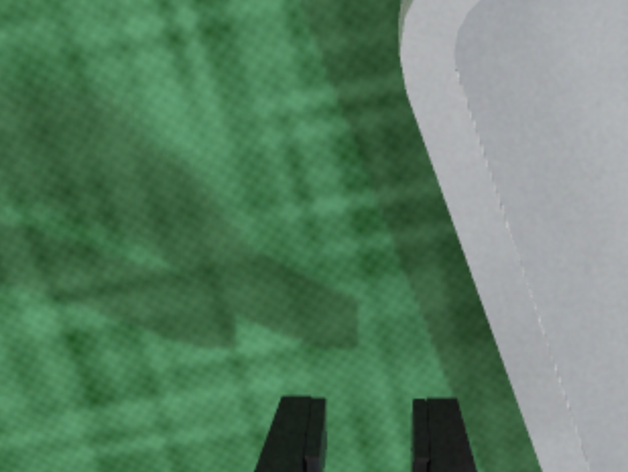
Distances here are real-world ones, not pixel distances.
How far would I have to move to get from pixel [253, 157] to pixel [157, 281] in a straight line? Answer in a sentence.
I'd say 28 millimetres.
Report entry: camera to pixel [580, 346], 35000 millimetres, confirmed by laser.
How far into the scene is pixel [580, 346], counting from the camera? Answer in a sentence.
Roughly 157 millimetres. The 35000 millimetres figure must have the wrong number or unit.
